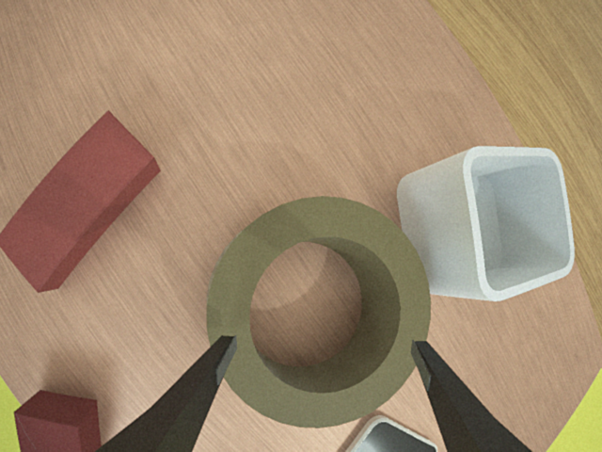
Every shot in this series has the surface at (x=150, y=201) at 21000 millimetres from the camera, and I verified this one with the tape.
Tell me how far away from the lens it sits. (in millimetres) Roughly 194 millimetres. The 21000 millimetres figure must have the wrong number or unit.
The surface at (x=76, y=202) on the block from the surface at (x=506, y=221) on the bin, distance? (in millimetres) 283 millimetres
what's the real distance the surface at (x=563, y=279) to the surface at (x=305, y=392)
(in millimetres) 276 millimetres
